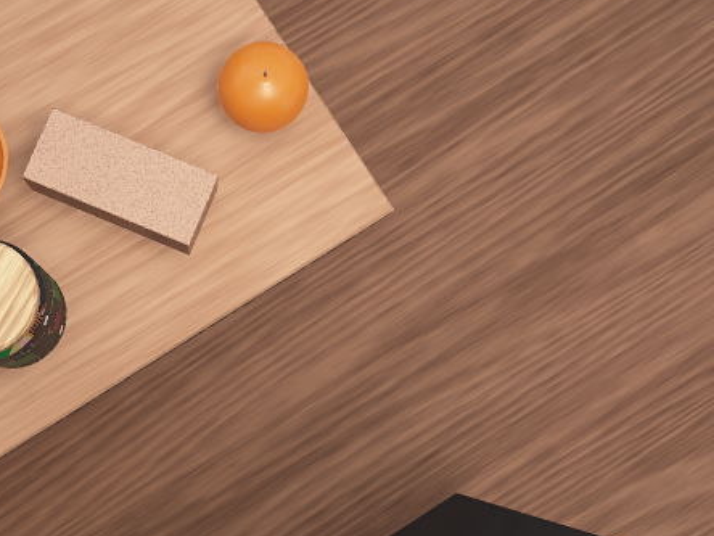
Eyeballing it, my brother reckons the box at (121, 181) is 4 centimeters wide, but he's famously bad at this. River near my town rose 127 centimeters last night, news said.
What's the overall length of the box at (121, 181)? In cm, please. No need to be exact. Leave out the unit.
13
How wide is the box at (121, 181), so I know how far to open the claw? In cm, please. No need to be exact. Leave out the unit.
6
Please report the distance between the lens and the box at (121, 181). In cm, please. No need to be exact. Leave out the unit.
85
